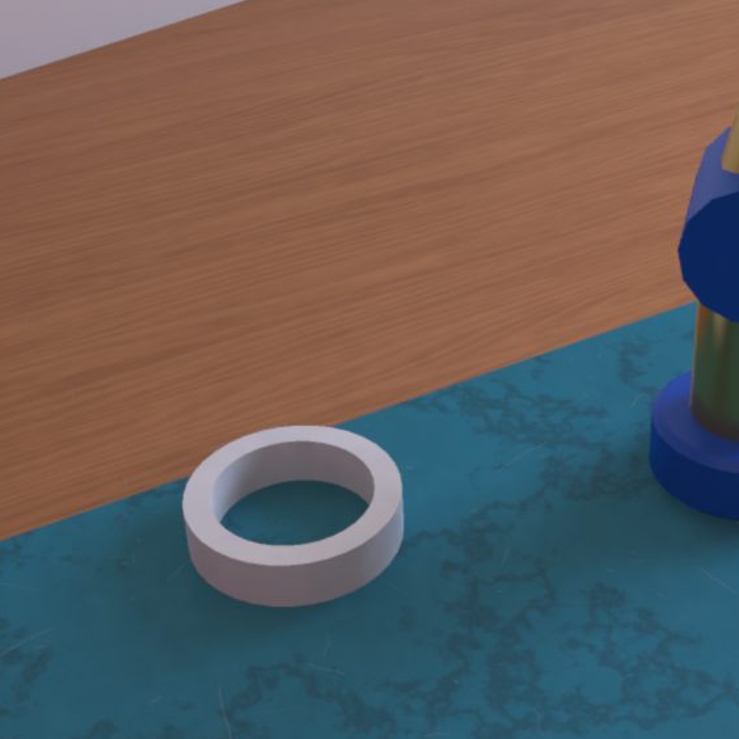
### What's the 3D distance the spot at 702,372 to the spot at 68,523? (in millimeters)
It's about 309 mm.

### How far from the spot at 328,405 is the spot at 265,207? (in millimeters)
approx 542 mm

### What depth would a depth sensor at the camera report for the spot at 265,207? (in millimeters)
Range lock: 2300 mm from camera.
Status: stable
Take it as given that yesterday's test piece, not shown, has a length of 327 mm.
Depth: 2300 mm.

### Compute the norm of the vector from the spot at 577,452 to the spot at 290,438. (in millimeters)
It comes to 146 mm.

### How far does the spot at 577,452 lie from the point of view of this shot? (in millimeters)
It's 746 mm away.

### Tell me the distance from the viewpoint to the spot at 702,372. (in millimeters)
685 mm from the camera.

